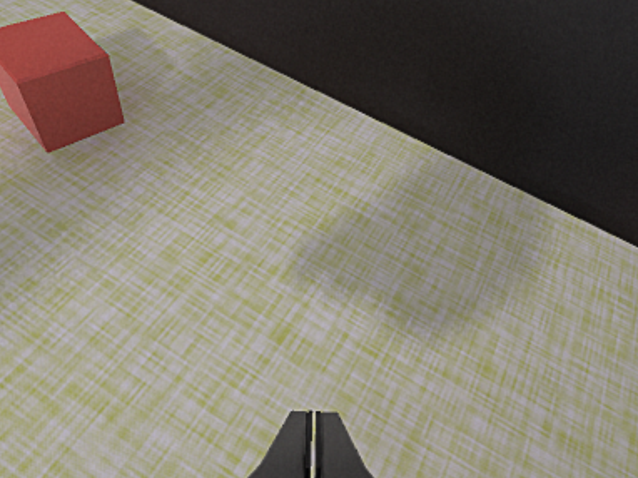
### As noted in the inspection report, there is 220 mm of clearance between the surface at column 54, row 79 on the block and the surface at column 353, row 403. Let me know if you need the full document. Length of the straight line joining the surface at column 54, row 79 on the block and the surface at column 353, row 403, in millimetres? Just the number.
220

